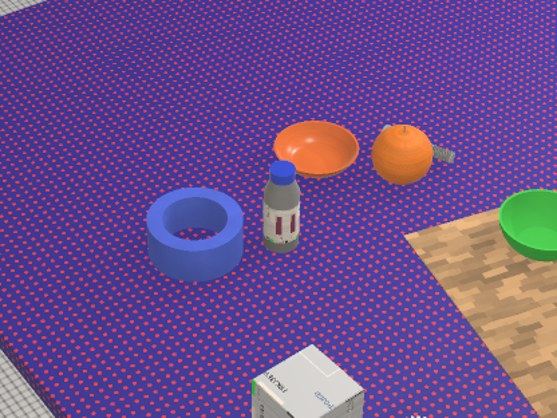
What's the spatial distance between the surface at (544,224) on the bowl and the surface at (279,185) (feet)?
1.1 feet
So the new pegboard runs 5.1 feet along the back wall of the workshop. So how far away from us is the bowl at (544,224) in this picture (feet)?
5.7 feet
